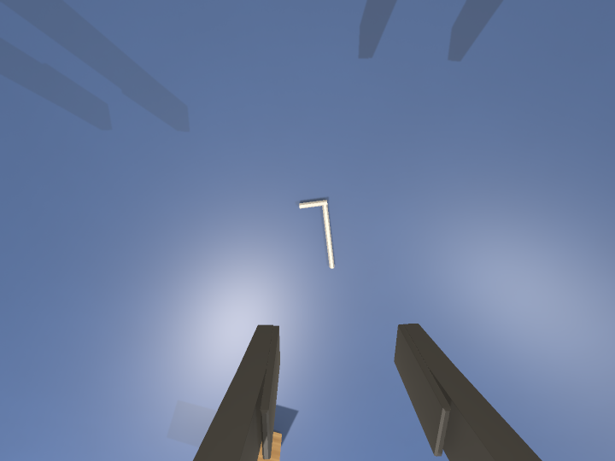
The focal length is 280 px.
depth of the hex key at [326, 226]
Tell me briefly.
Around 16.9 cm.
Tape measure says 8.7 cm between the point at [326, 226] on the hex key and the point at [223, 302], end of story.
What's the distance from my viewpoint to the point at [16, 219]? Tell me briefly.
It's 17.1 cm away.
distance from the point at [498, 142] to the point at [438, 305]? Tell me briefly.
I get 10.6 cm.
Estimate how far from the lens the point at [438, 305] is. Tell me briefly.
Depth: 19 cm.
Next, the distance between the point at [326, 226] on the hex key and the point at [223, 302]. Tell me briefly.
That's given as 8.7 cm.
